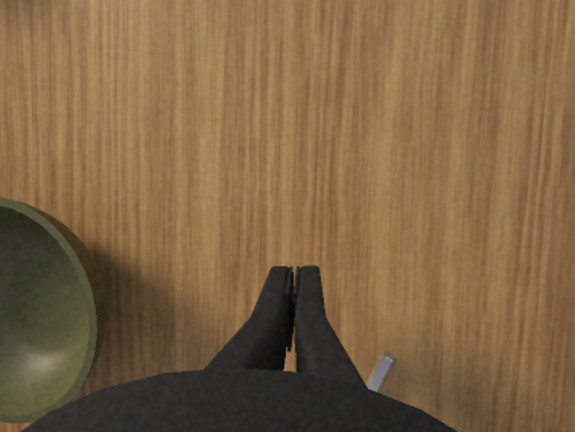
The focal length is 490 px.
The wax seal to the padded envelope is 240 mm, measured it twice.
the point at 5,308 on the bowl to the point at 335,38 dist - 169 mm
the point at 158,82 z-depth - 180 mm
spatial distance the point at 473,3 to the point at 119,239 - 150 mm
